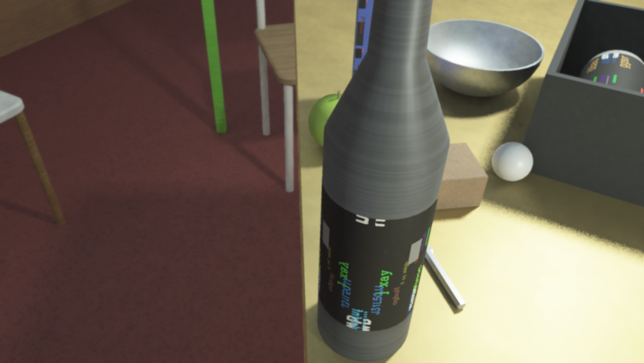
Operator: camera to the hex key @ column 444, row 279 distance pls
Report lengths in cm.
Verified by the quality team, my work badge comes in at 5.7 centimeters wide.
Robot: Approximately 46 cm
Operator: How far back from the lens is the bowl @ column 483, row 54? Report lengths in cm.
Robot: Approximately 79.1 cm
